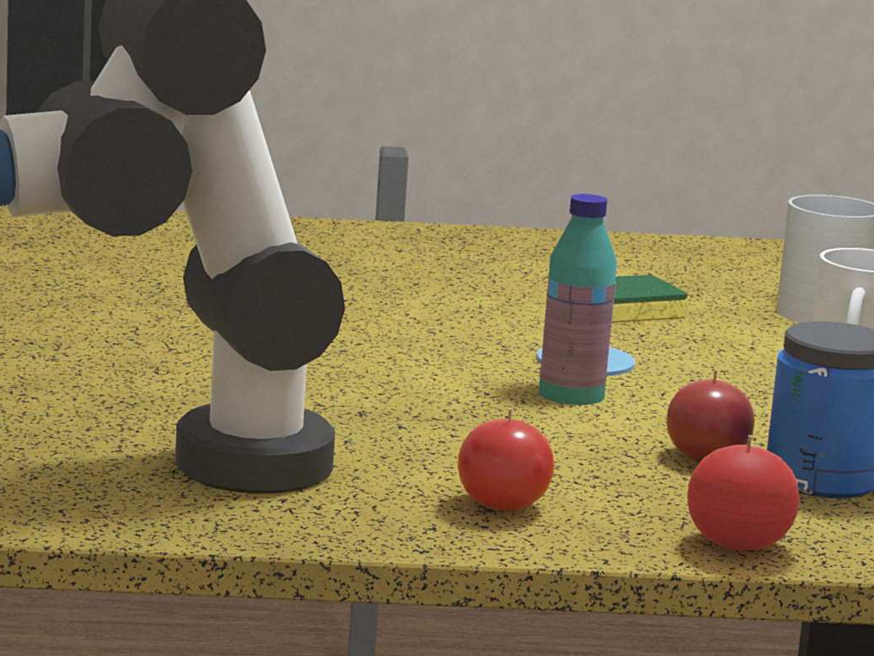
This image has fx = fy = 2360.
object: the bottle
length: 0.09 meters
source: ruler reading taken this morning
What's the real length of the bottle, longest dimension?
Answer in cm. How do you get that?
True span ≈ 9.0 cm, as given
Answer: 9.0 cm
